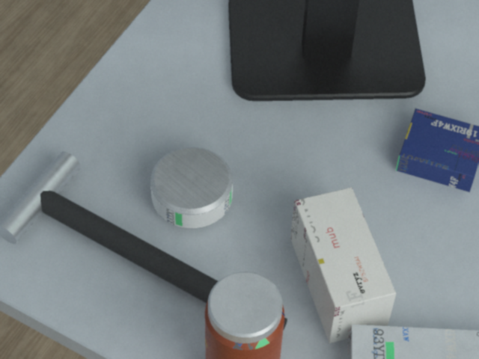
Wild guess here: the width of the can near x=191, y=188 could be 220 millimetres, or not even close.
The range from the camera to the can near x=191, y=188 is 1187 millimetres.
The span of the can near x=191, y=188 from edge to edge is 83 millimetres.
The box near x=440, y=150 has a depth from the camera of 1227 millimetres.
